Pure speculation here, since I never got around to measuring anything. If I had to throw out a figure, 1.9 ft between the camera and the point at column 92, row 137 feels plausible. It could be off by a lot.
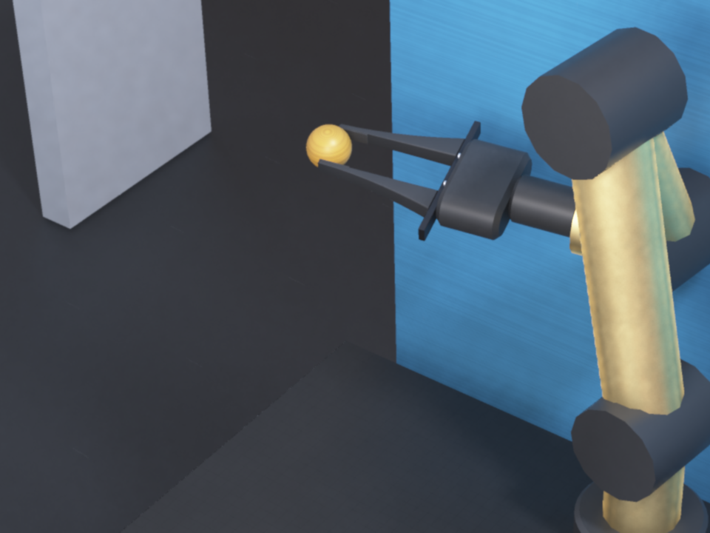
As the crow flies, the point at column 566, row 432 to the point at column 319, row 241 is 5.3 ft.
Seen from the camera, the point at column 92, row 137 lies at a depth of 11.9 ft.
